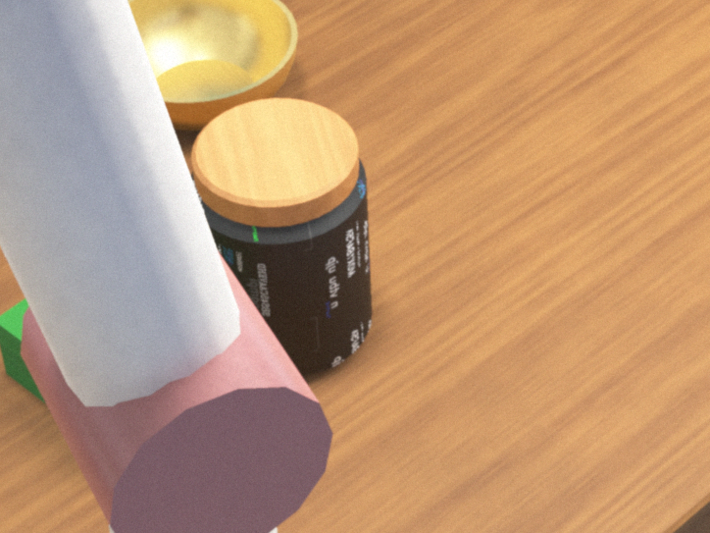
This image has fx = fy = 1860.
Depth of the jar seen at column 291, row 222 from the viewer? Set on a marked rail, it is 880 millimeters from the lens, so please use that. 880 millimeters
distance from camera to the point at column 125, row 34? 547 millimeters
